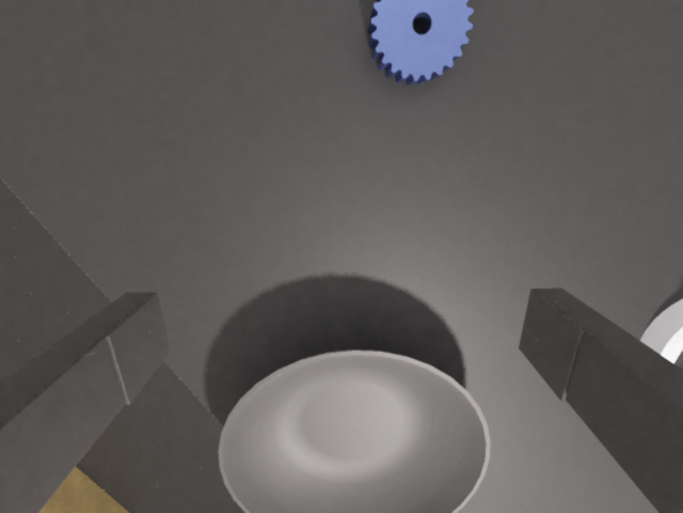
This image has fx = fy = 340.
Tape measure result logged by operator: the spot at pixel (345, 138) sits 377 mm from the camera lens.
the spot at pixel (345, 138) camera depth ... 377 mm
